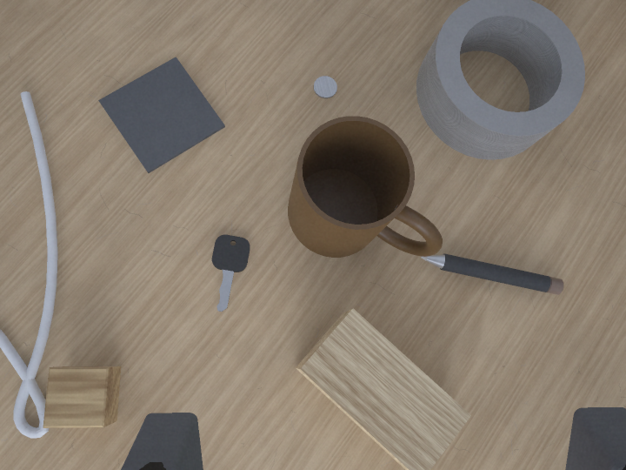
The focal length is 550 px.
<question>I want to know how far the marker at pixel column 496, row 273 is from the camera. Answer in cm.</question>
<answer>39.8 cm.</answer>
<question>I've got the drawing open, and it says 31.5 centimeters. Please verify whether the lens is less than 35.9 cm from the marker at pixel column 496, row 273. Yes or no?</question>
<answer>Yes.</answer>
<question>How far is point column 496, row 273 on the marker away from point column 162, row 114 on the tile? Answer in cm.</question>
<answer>21.3 cm.</answer>
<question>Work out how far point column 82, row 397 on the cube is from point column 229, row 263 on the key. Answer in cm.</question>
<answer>9.9 cm.</answer>
